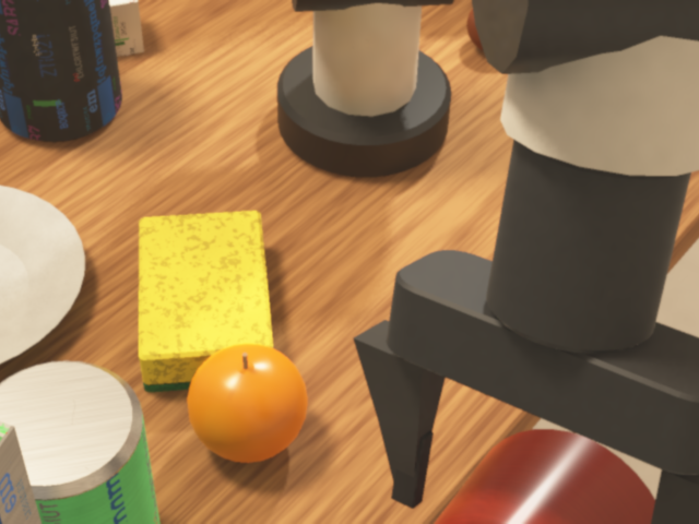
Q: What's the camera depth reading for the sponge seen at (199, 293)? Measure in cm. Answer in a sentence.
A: The camera is separated from the sponge seen at (199, 293) by 71.4 cm.
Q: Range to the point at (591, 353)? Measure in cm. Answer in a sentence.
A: Measured from the camera, the point at (591, 353) is 41 cm away.
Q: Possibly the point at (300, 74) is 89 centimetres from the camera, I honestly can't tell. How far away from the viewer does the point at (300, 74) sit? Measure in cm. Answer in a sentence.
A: Relative to the camera, the point at (300, 74) sits at a depth of 84.7 cm.
